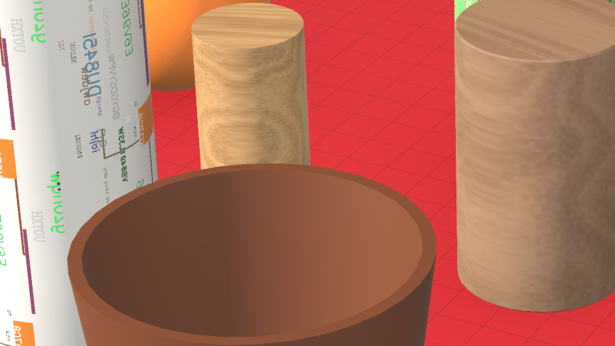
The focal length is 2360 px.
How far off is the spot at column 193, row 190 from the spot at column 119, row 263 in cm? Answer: about 2.5 cm
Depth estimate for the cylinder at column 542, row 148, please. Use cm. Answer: about 61.9 cm
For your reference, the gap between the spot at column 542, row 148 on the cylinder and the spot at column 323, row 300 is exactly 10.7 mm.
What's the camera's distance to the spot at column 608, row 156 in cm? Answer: about 62.7 cm
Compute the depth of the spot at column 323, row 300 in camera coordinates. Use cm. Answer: about 53.6 cm
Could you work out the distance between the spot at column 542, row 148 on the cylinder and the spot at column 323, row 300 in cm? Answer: About 10.7 cm, going by the photo. Is 10.7 mm a typo?
